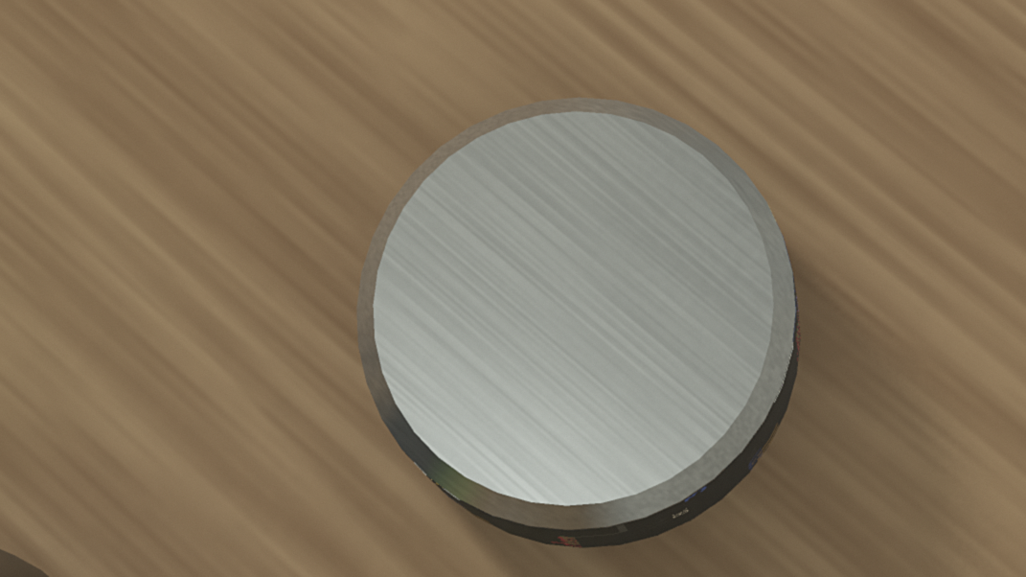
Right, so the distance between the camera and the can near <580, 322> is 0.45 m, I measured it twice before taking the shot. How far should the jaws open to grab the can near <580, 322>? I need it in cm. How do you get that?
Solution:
Depth: about 45.0 cm (your figure)
Edge pixels: (424, 162), (741, 480)
Apparent size = sqrt((741 - 424)^2 + (480 - 162)^2) = 449 px
Focal length: about 2810 px
True size = depth * apparent size / focal length = 45.0 * 449 / 2810 = 7.2 cm
